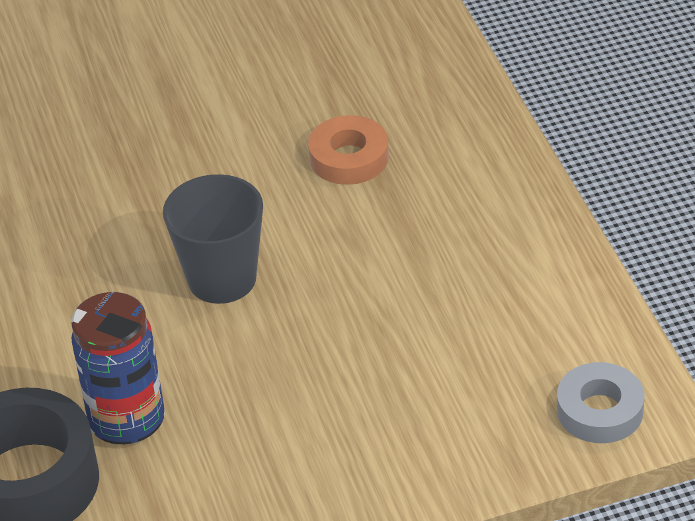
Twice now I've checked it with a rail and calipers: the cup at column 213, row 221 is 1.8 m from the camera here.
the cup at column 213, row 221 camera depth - 1.8 m.
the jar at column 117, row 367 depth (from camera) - 1.6 m.
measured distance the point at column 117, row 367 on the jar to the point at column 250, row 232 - 0.2 m.
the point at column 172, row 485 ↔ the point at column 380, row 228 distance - 0.3 m.
